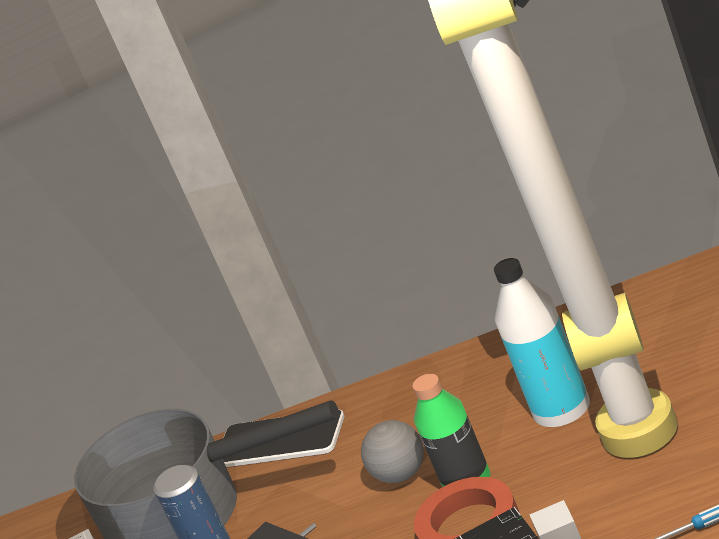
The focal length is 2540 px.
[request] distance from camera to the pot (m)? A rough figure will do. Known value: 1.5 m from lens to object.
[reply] 1.5 m
